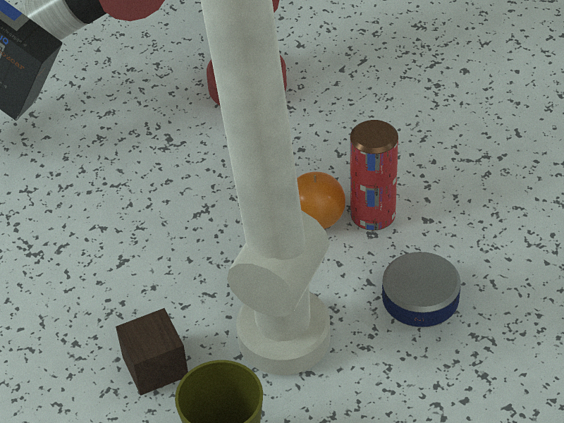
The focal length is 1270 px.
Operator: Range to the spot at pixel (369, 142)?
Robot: ~1.39 meters
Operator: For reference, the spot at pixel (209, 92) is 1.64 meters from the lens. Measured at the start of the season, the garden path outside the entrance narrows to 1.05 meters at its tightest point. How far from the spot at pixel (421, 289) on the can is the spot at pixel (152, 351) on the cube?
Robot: ~0.3 meters
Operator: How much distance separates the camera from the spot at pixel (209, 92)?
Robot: 1.64 meters
